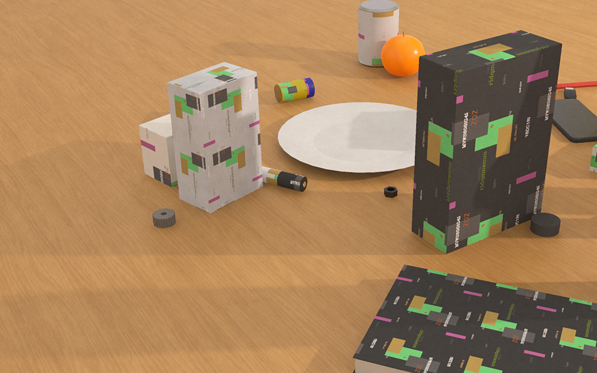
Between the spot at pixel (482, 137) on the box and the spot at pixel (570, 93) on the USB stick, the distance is 52.4 cm.
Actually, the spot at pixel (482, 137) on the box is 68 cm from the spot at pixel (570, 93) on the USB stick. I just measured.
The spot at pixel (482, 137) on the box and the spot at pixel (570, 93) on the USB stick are 68 cm apart.
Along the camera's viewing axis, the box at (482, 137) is 119.8 cm out.
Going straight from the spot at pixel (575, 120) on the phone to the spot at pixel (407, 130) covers 33.7 cm.
